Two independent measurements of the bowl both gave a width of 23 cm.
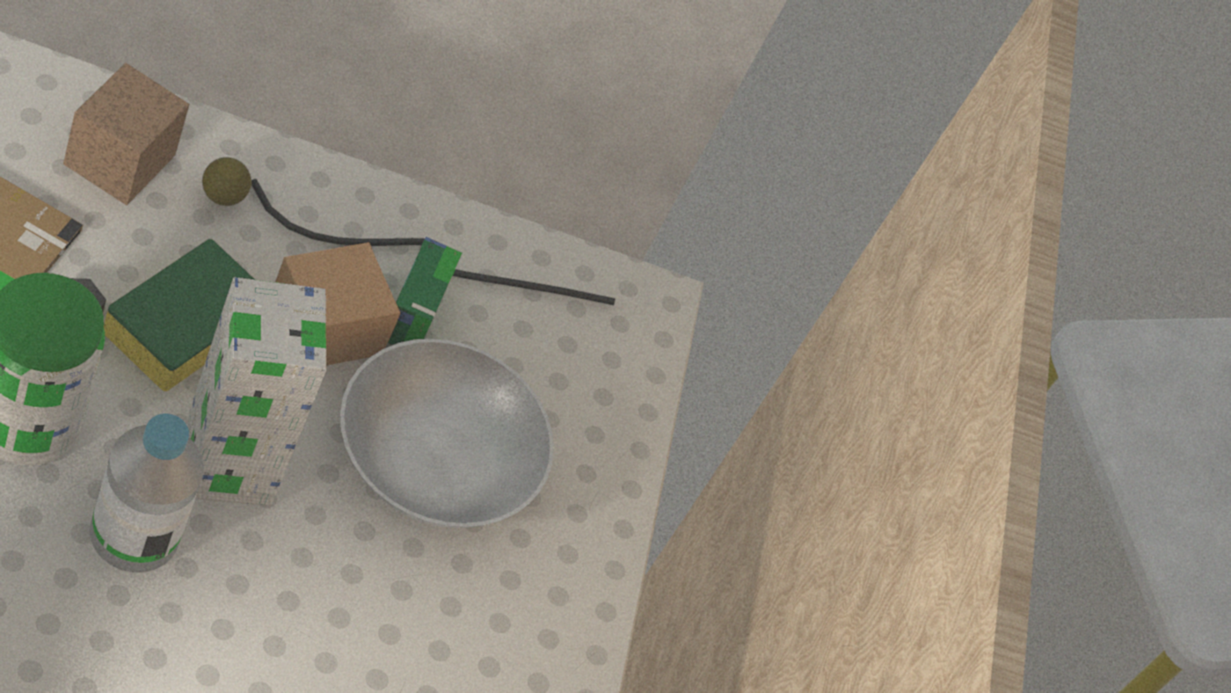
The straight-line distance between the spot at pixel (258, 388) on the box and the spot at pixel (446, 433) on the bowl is 34 cm.
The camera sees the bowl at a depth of 259 cm.
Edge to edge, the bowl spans 23 cm.
